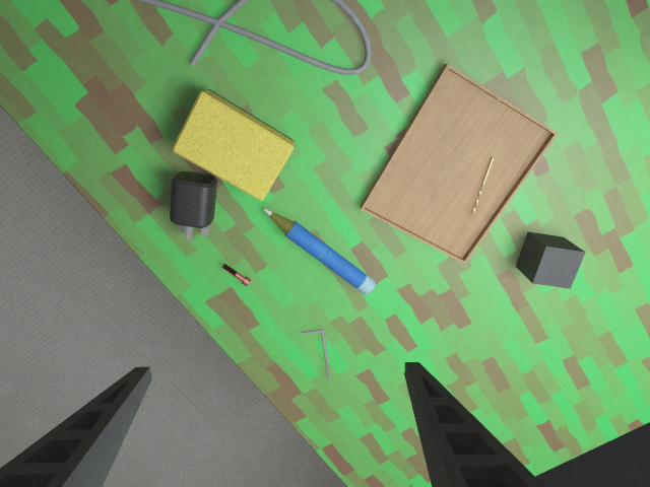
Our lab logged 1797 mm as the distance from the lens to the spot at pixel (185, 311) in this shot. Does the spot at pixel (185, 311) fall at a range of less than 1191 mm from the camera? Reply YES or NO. NO.
